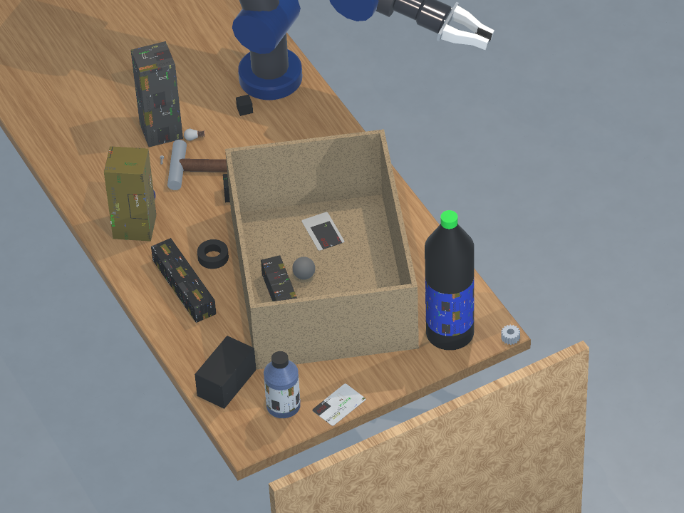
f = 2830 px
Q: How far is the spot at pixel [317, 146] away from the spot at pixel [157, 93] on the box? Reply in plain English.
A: I'd say 0.35 m.
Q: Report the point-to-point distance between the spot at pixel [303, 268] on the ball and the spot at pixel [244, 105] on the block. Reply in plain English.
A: About 0.46 m apart.
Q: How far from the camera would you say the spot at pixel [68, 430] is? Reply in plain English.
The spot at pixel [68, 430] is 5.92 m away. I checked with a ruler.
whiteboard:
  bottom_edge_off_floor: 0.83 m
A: Depth: 5.92 m.
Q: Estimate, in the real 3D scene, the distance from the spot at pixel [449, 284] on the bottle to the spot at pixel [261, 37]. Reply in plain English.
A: I get 0.75 m.
